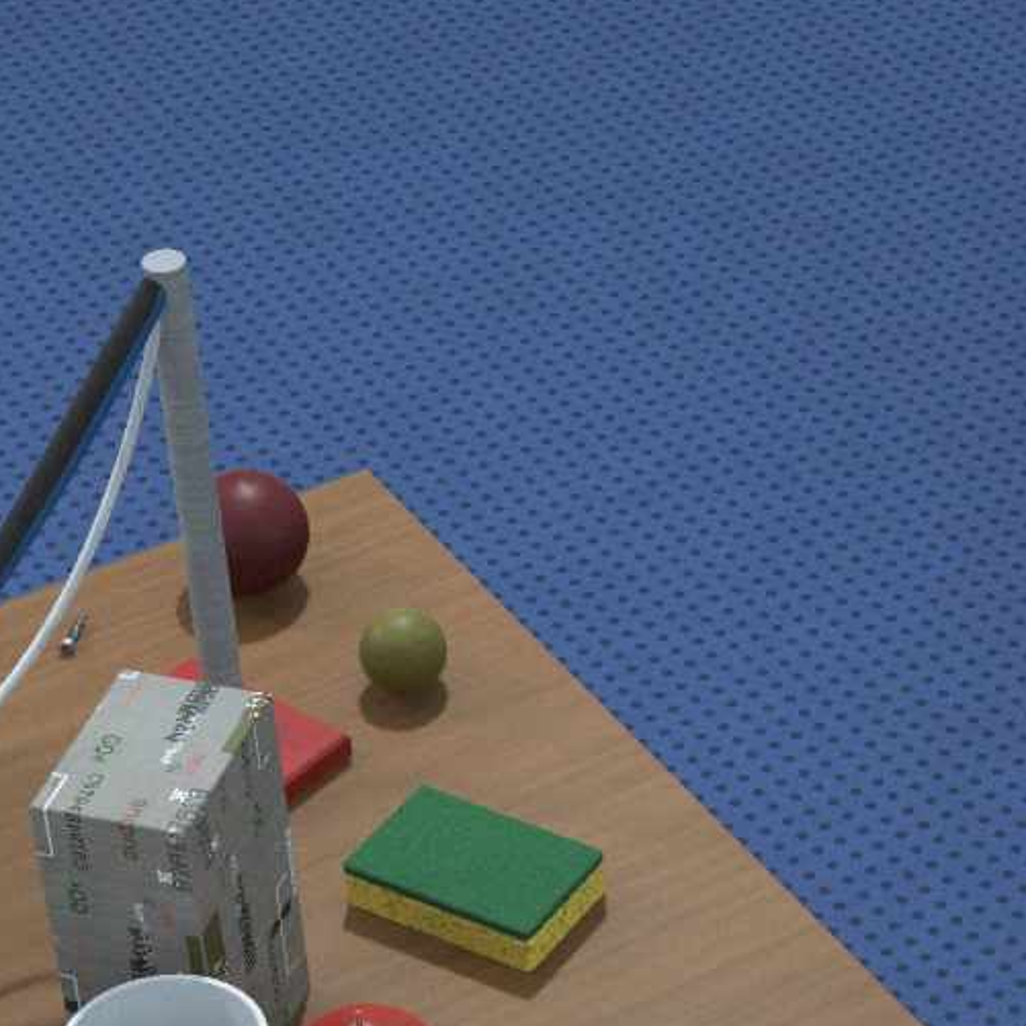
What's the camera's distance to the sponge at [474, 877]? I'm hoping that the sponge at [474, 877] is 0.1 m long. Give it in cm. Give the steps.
Physical size ≈ 10.8 cm
Endpoints: (369, 836), (580, 917)
Size in the image = sqrt((580 - 369)^2 + (917 - 836)^2) = 226 px
Focal length ≈ 4100 px
Depth = focal length * physical size / size in the image = 4100 * 10.8 / 226 = 195.9 cm
